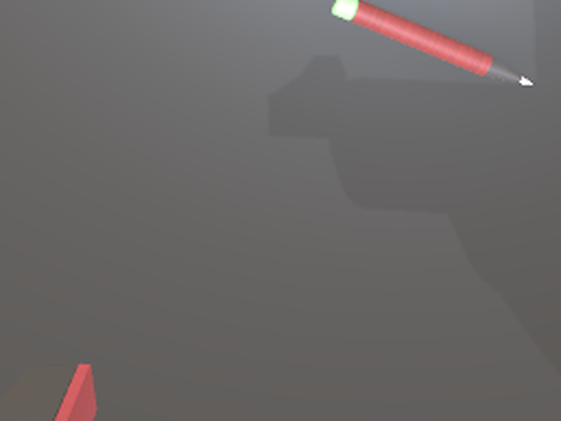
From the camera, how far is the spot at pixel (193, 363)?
roughly 20 inches
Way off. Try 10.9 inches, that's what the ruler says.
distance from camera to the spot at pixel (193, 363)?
10.9 inches
